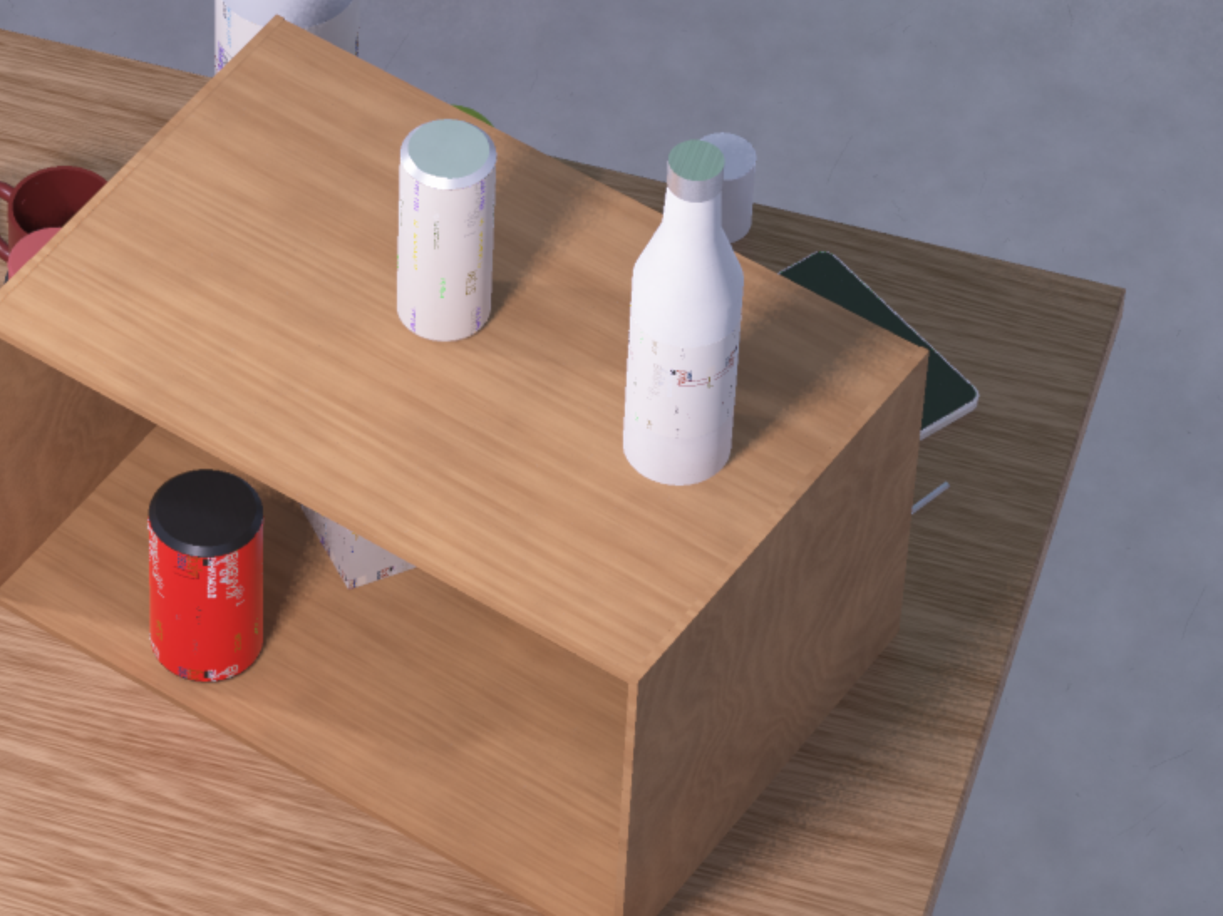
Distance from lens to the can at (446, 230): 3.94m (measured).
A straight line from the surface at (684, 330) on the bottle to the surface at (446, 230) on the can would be 0.17m long.
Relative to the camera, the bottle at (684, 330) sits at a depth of 3.85m.
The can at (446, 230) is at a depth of 3.94m.
